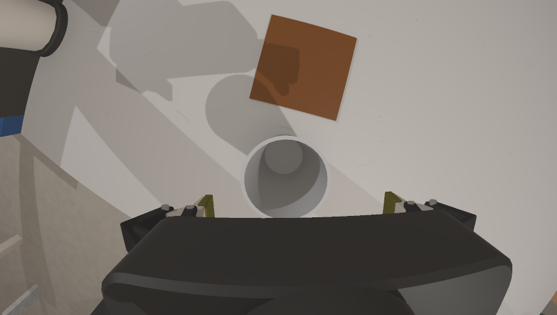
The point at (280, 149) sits 30.8 centimeters from the camera.
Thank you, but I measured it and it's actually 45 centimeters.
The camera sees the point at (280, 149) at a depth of 45 centimeters.
